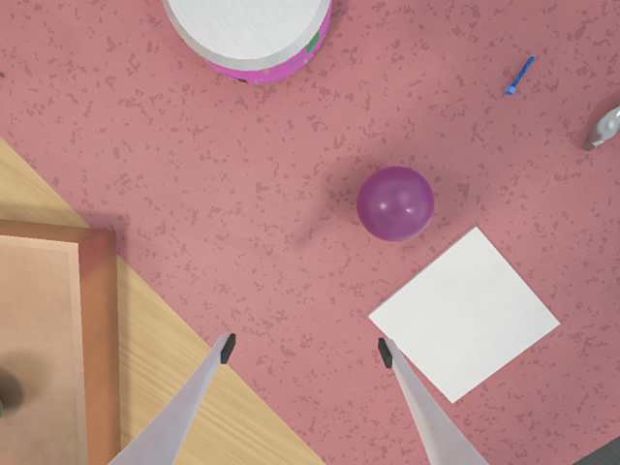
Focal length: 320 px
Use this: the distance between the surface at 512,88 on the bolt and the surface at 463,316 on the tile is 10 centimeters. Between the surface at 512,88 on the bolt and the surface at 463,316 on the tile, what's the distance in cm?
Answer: 10 cm
